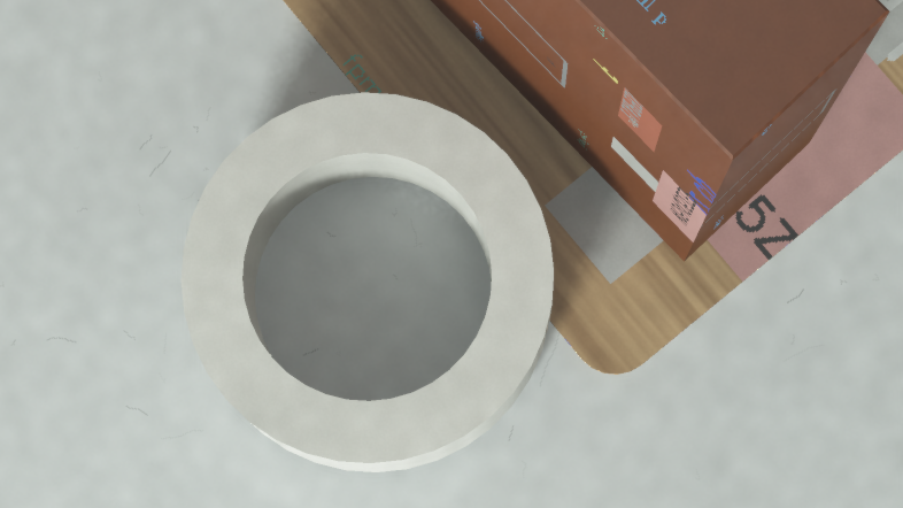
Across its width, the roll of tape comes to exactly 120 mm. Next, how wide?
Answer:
120 mm
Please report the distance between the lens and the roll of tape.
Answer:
972 mm
